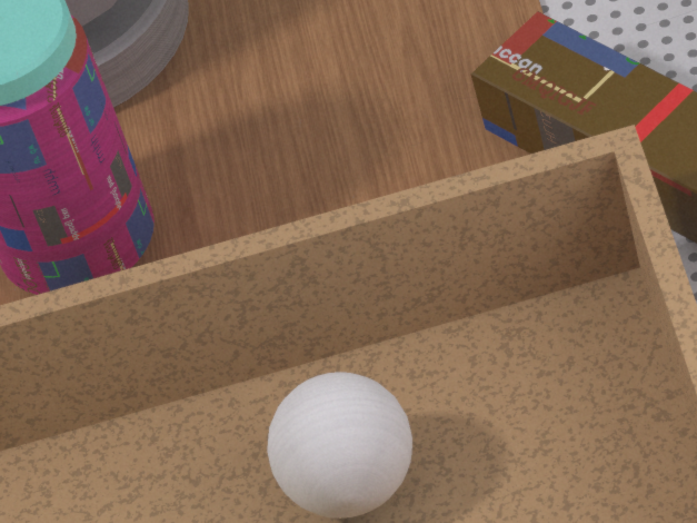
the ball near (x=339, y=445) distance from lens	1.26 m
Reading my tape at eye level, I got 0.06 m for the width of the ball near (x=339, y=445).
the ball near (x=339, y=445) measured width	0.06 m
